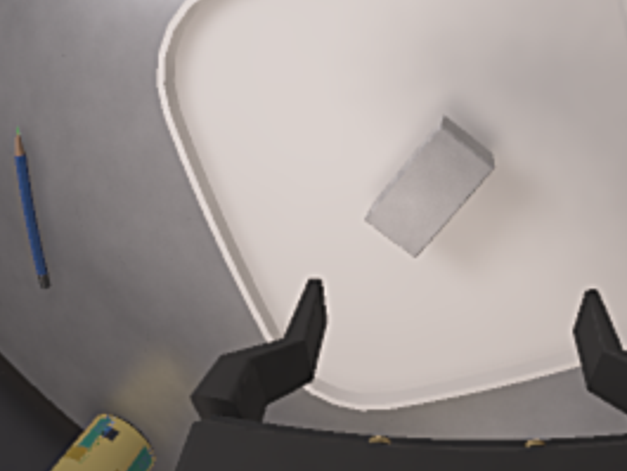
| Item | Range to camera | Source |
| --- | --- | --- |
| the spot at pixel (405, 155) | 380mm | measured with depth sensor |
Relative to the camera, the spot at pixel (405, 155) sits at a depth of 380mm.
